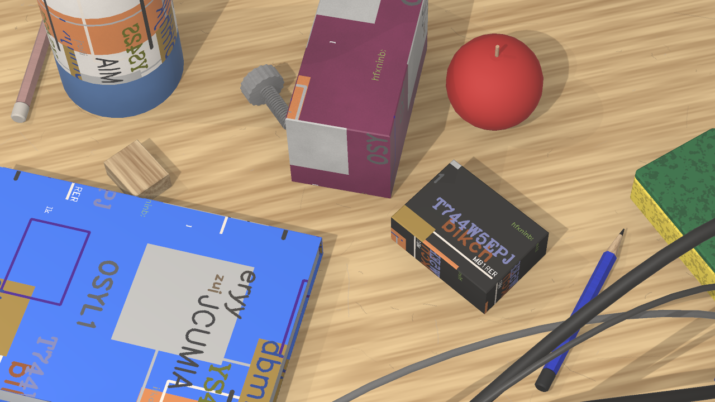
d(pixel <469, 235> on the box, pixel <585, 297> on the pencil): 3.3 inches
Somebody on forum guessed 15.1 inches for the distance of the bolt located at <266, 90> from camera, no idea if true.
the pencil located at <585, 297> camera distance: 41.8 inches
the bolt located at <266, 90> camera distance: 44.8 inches
